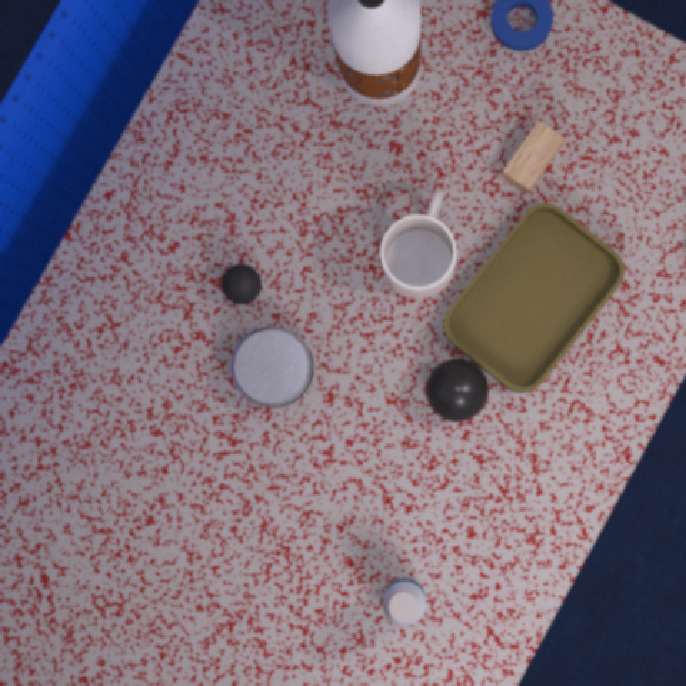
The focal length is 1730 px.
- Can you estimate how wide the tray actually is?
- My estimate is 0.13 meters.
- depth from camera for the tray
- 1.85 meters or so.
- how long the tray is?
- Roughly 0.18 meters at its longest.
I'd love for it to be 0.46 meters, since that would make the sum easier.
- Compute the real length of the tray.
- close to 0.18 meters
